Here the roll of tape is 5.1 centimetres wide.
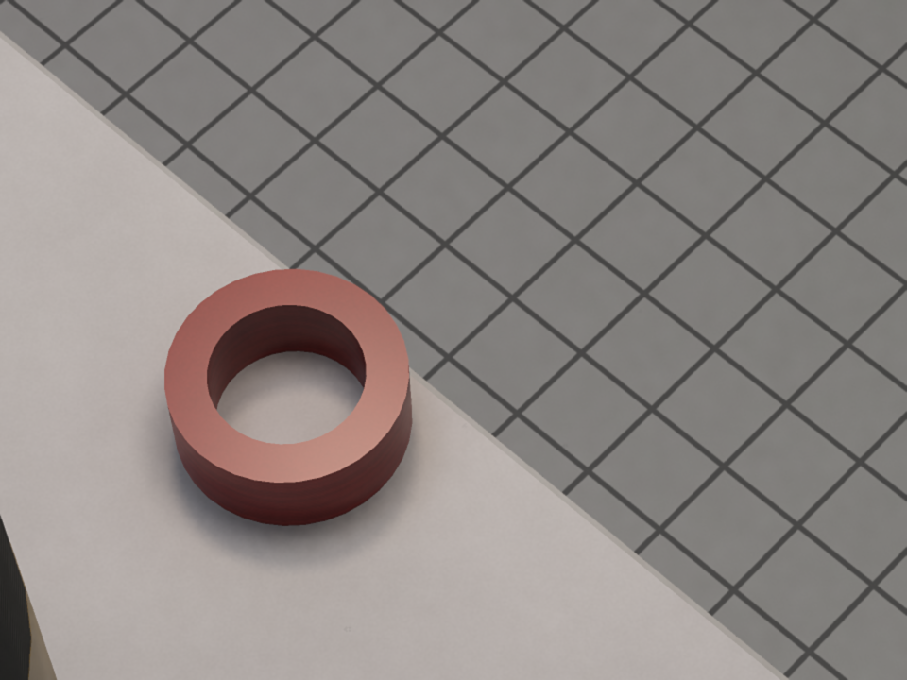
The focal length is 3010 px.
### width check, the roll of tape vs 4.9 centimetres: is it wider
yes

